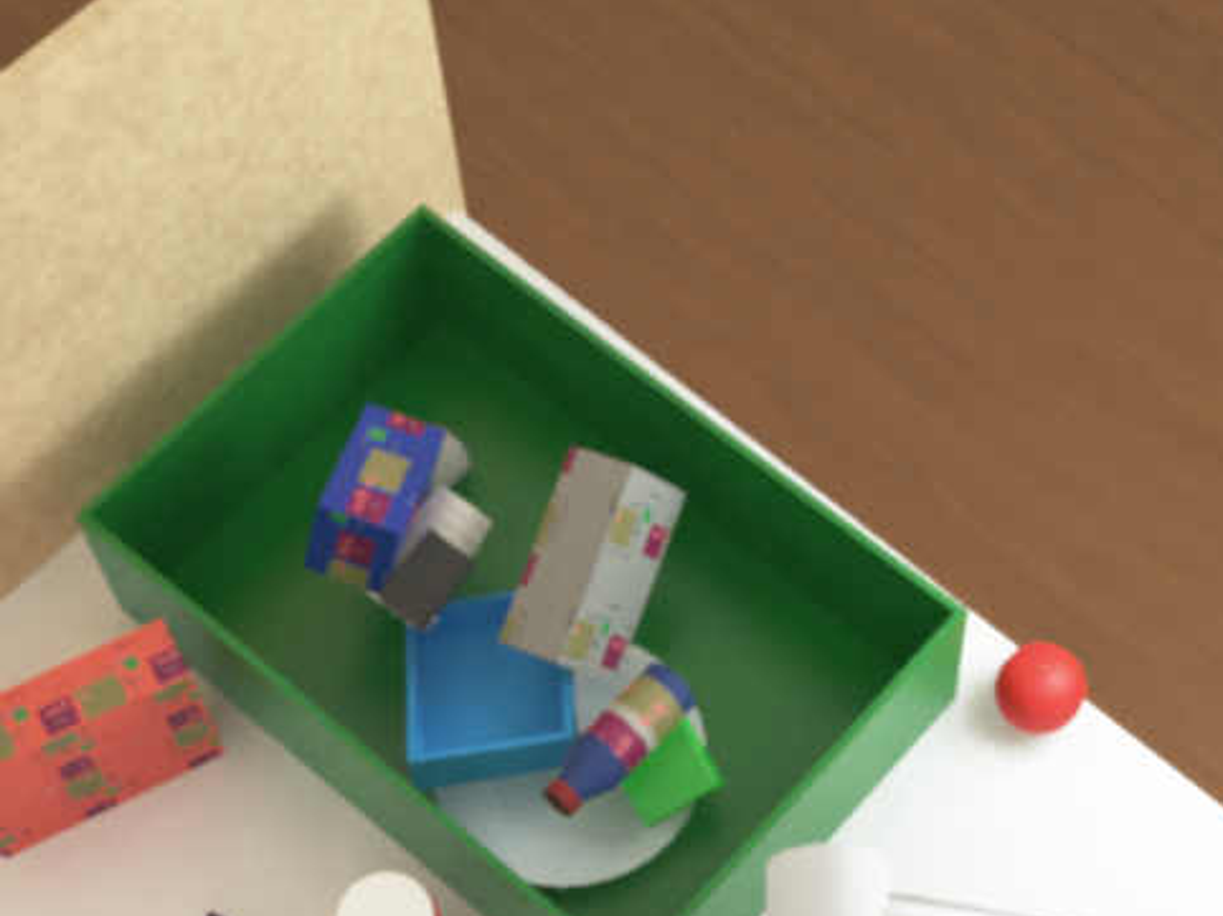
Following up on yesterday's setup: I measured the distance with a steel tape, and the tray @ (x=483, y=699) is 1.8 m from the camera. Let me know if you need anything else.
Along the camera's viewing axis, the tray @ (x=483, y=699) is 1.8 m out.
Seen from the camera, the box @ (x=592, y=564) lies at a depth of 1.7 m.
